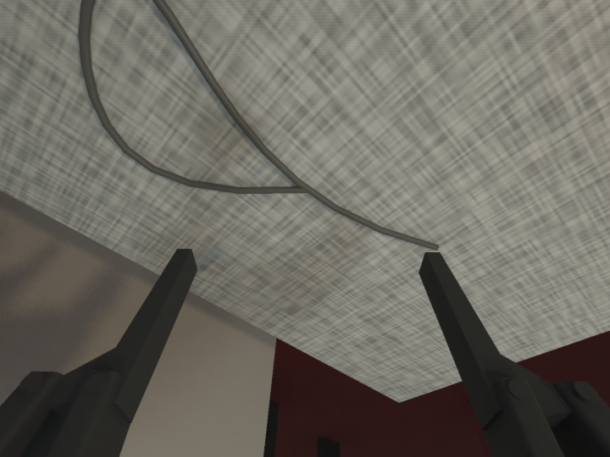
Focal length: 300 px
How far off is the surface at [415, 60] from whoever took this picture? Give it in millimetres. 178mm
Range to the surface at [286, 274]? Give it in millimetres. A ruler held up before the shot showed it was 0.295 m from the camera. 295mm
